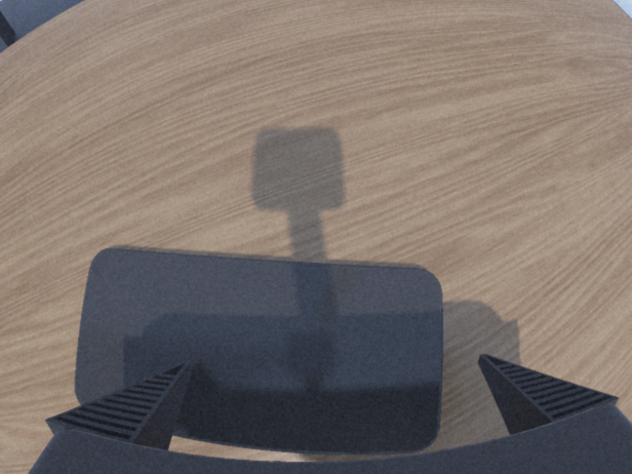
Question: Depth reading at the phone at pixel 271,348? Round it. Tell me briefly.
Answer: Roughly 12 centimetres.

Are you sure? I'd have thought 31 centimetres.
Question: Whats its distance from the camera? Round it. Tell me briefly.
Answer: Approximately 12 centimetres.

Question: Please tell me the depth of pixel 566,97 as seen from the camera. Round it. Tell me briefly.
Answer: Somewhere near 18 centimetres.

